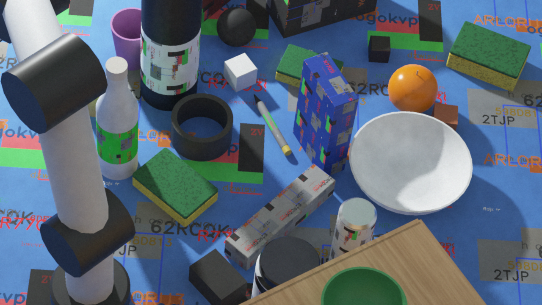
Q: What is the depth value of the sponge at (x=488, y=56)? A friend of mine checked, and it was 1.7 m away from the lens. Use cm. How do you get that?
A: Depth ≈ 170.0 cm (your figure)
No estimate is needed, so the answer is 170.0 cm.
